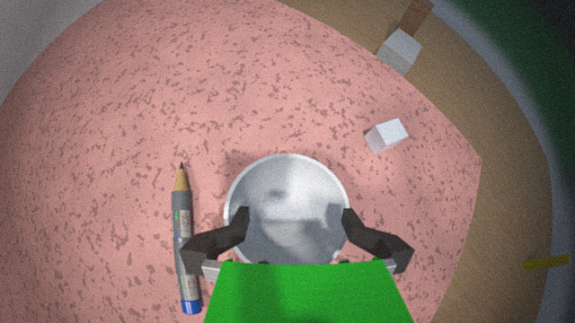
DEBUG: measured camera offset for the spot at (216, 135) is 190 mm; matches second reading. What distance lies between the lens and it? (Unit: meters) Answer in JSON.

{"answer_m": 0.19}

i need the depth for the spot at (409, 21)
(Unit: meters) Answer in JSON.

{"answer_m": 1.118}

